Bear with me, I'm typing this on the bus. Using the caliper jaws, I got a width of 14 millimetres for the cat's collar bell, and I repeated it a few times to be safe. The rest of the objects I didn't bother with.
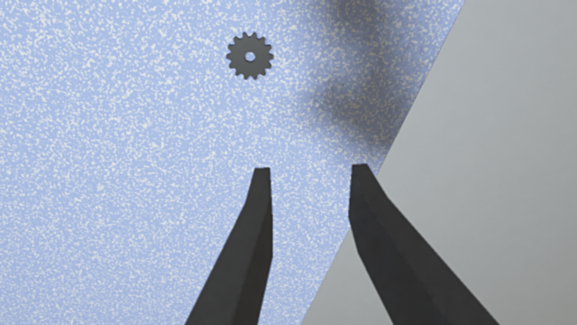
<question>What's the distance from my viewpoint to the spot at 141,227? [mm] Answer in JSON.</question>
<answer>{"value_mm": 487}</answer>
